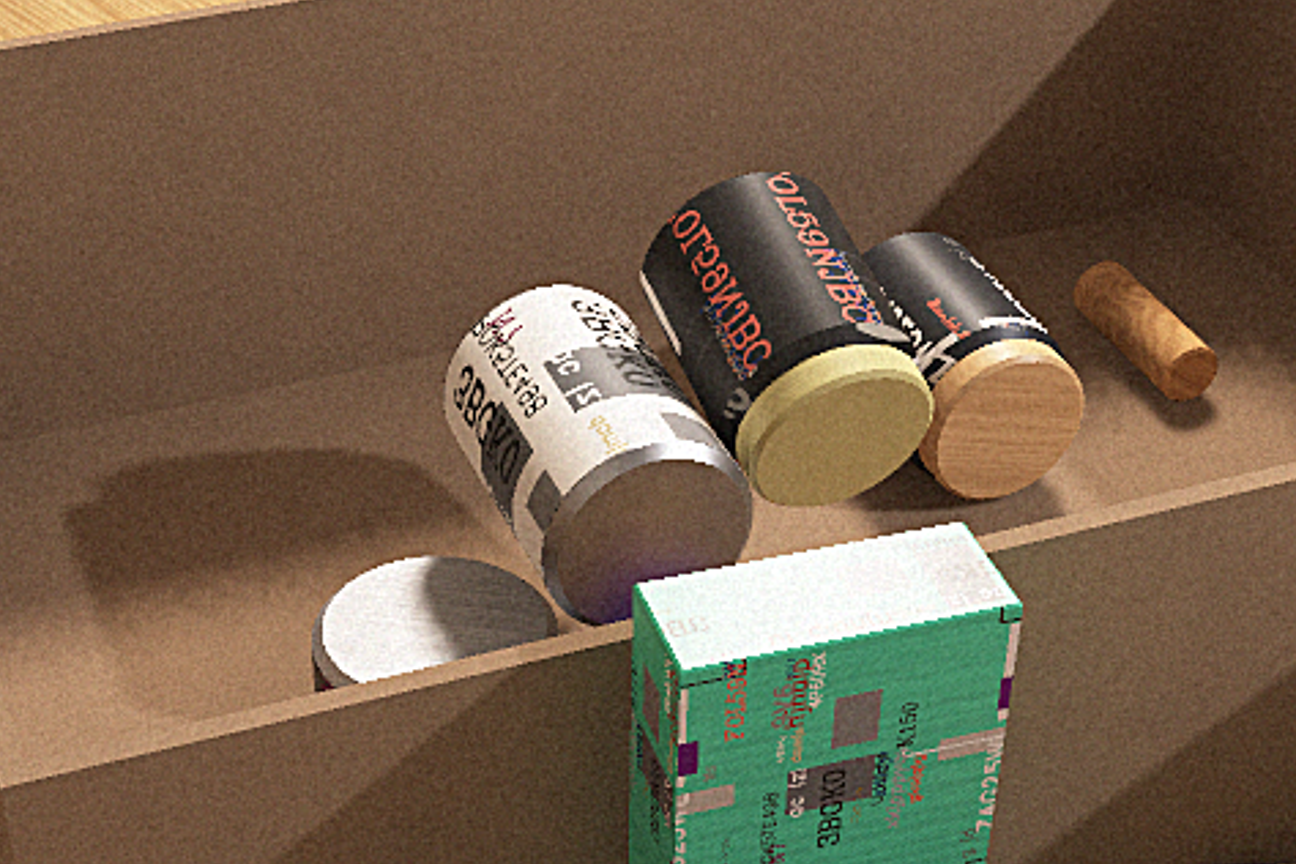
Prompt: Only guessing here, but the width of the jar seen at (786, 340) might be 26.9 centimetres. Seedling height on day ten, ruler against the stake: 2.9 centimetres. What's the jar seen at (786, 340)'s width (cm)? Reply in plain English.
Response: The width across the jar seen at (786, 340) works out to 6.9 centimetres.

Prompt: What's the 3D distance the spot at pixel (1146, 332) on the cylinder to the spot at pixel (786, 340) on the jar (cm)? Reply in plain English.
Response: Measured point to point, the spot at pixel (1146, 332) on the cylinder and the spot at pixel (786, 340) on the jar are 27.5 centimetres apart.

